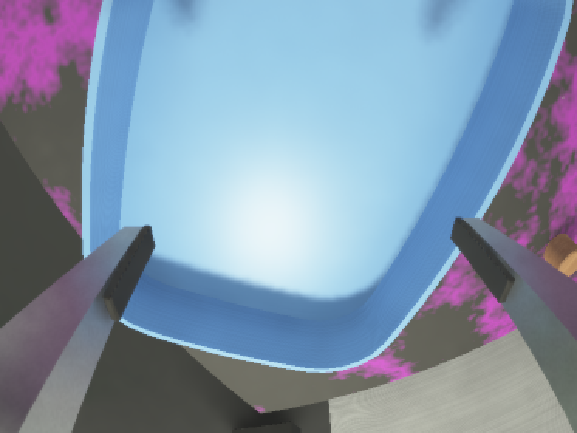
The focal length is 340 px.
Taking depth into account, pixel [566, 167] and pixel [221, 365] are 29.2 cm apart.
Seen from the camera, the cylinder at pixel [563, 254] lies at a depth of 18 cm.
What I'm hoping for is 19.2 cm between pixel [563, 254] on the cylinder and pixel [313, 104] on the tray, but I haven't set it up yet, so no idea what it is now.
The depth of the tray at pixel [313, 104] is 14.5 cm.
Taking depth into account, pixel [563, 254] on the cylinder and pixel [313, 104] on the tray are 20 cm apart.
